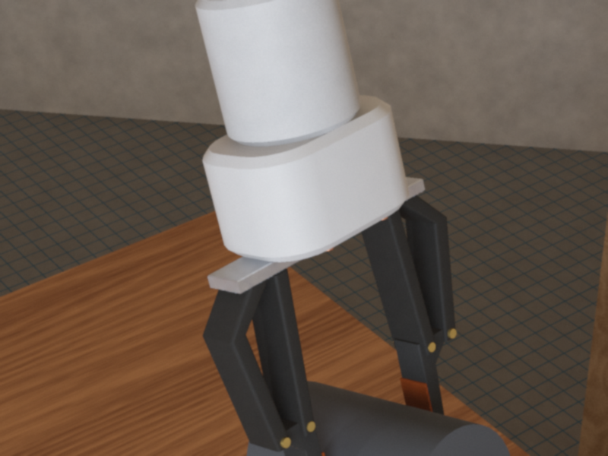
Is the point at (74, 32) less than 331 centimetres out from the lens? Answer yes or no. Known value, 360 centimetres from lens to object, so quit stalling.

no

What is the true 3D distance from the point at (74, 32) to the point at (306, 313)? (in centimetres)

211

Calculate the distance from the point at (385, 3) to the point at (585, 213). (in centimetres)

63

